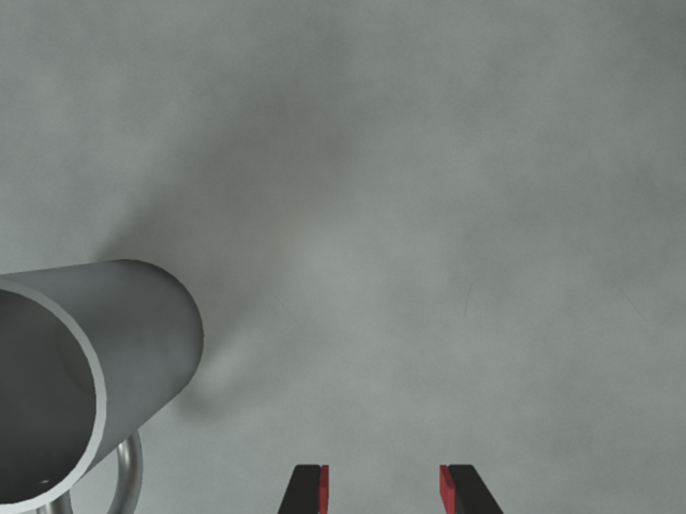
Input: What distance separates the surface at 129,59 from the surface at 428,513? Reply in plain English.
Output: My estimate is 25.2 cm.
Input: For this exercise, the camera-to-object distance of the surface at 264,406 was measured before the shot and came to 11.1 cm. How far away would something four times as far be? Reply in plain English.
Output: That would be 44.4 cm.
